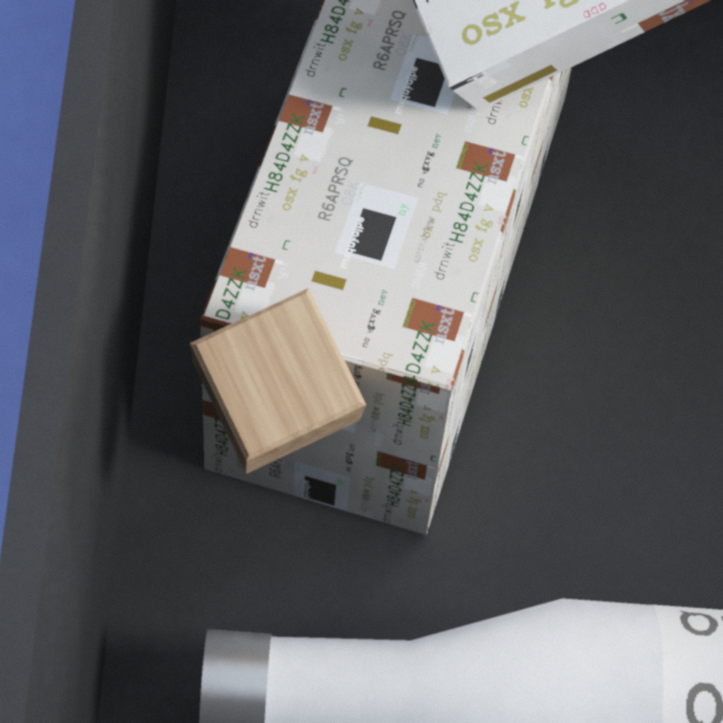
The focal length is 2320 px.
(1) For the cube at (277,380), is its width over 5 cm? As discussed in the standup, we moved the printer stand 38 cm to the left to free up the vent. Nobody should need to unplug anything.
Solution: Nope.
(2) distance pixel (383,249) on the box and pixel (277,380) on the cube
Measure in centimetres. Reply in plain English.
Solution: I get 6 cm.
